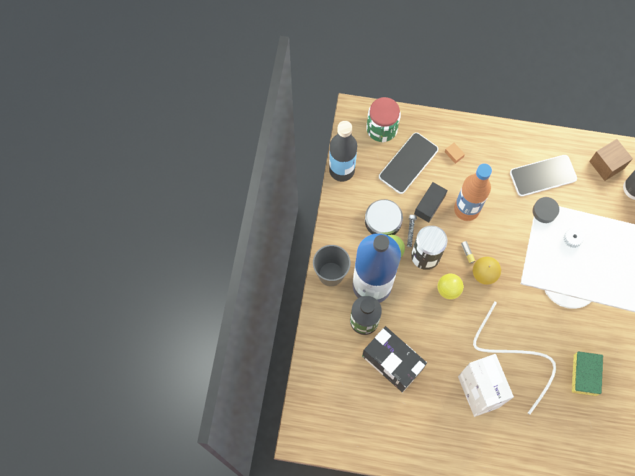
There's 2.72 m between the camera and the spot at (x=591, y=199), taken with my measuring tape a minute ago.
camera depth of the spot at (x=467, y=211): 2.63 m
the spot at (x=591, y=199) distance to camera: 2.72 m
